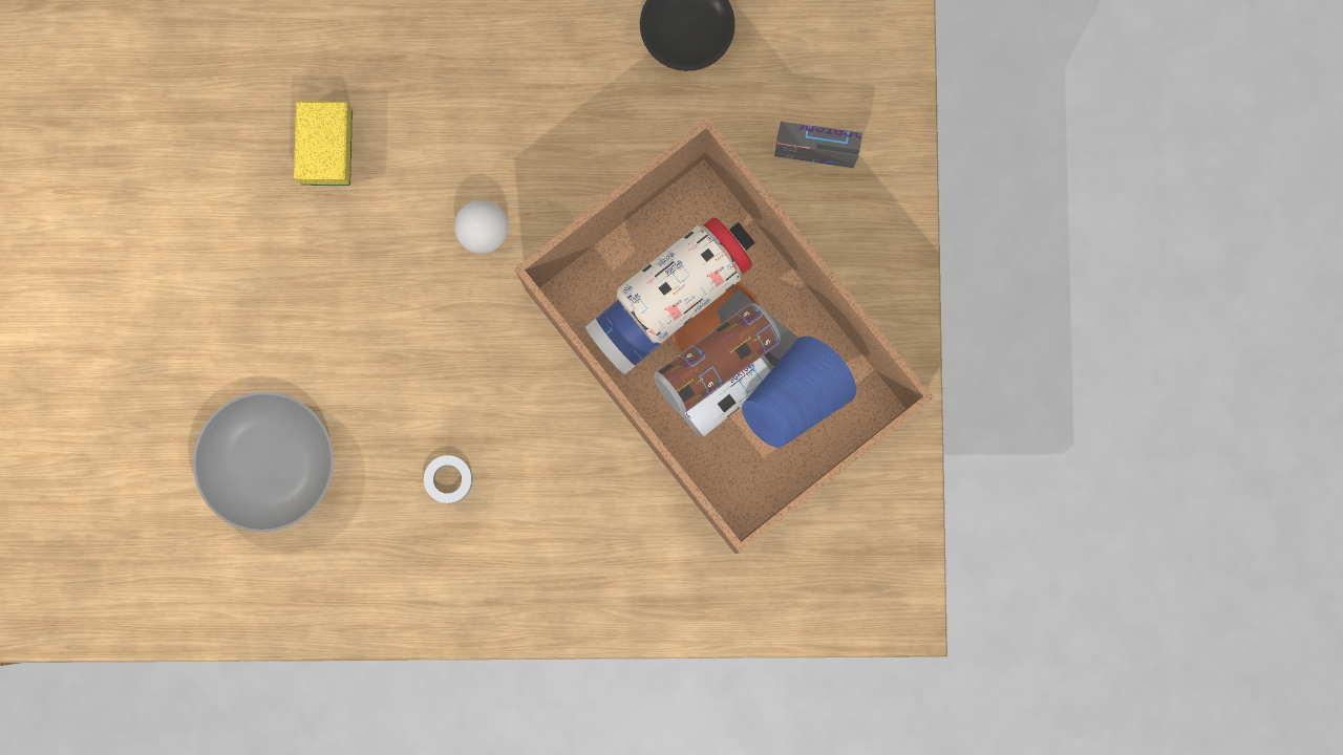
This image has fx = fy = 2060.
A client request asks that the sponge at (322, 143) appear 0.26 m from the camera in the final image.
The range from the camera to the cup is 2.15 m.
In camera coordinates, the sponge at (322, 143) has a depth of 2.3 m.
